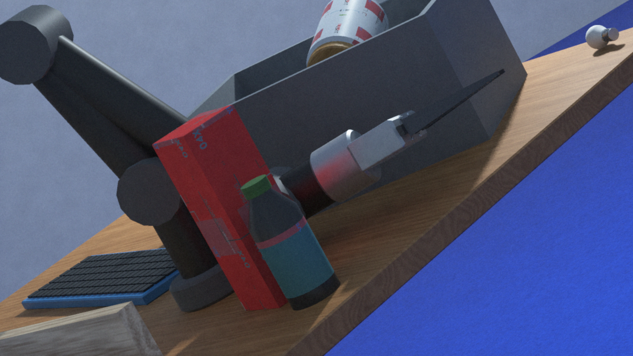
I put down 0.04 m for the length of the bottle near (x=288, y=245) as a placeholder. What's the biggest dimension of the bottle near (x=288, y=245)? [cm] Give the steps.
Depth ≈ 186.2 cm
Opposite edges: (252, 180), (319, 301)
Size in pixels = √((319 - 252)² + (301 - 180)²) = 138 px
Focal length ≈ 1810 px
Actual size = depth × size in pixels / focal length = 186.2 × 138 / 1810 = 14.2 cm
